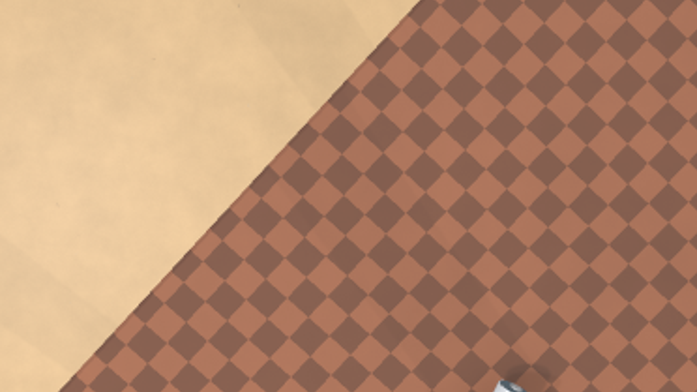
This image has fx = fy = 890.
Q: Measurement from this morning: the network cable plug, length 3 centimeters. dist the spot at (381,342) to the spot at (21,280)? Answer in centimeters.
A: 95 centimeters.
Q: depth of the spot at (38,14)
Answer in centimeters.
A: 123 centimeters.
